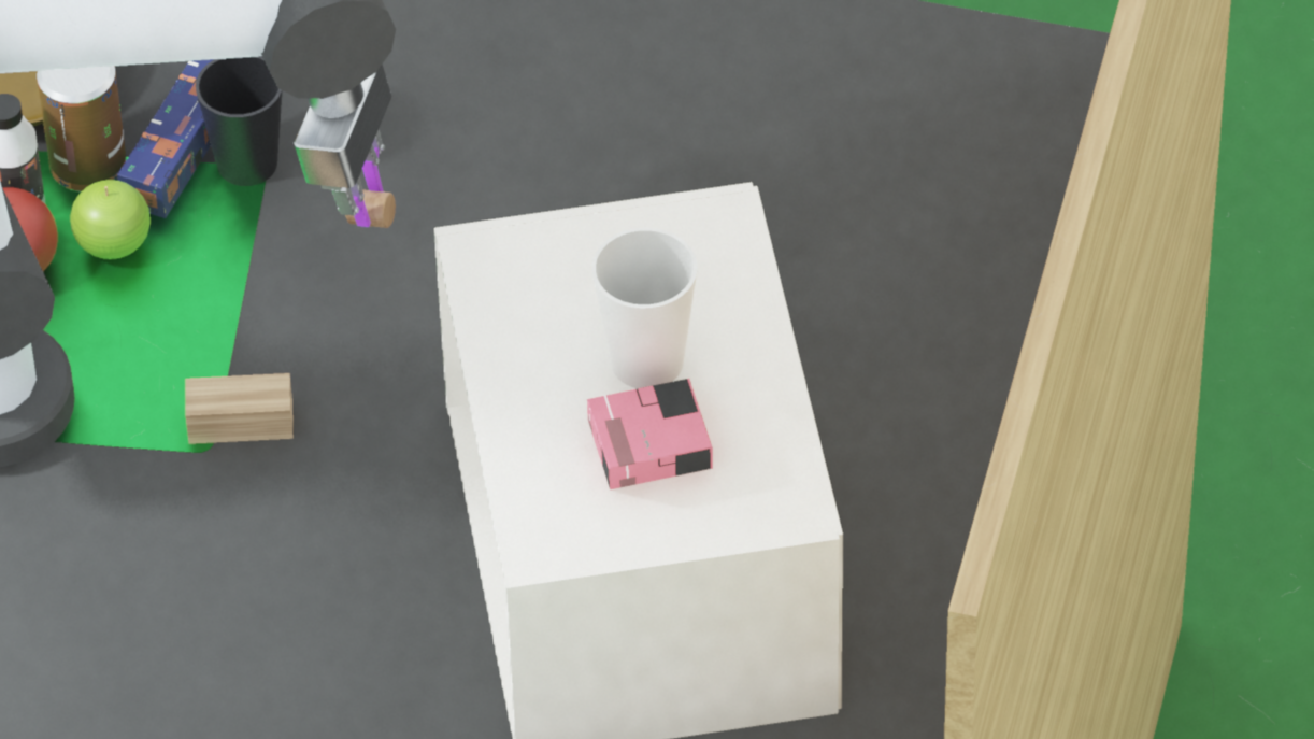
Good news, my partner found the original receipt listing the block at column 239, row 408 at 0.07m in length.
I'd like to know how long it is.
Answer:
0.07m
